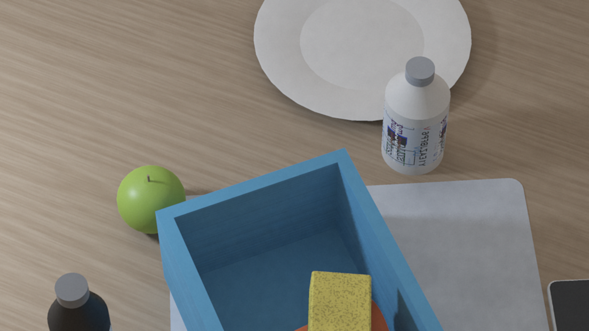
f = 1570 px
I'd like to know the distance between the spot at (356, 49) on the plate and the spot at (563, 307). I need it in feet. About 1.3 feet.
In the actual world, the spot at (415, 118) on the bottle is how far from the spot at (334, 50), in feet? About 0.7 feet.
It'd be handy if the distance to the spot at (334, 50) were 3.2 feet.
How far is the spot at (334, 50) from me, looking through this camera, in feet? About 5.9 feet.
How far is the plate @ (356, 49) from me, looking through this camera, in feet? About 5.9 feet.
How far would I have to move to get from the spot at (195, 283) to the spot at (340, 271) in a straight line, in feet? About 0.7 feet.
